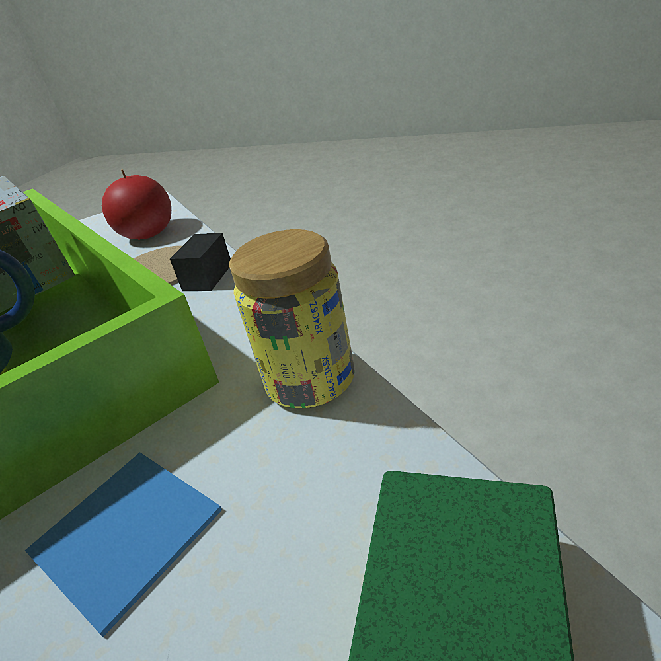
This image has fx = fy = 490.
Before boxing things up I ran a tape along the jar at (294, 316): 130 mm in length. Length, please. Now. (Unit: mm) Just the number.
130
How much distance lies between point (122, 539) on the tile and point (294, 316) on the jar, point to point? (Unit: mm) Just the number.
174
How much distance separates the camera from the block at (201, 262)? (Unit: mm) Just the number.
530
